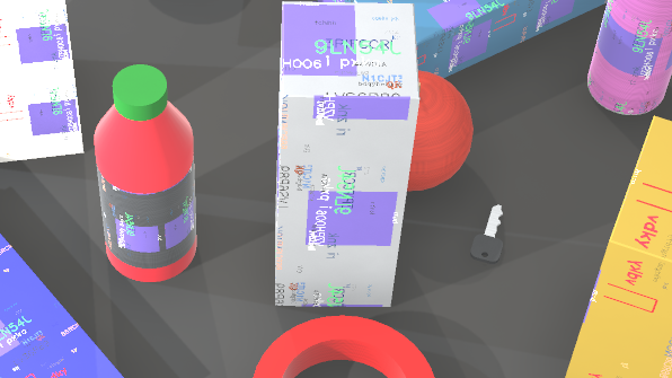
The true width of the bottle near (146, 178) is 2.1 inches.
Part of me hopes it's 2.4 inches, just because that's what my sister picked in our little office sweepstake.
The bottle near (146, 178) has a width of 2.1 inches.
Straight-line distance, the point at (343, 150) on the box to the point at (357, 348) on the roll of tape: 5.8 inches.
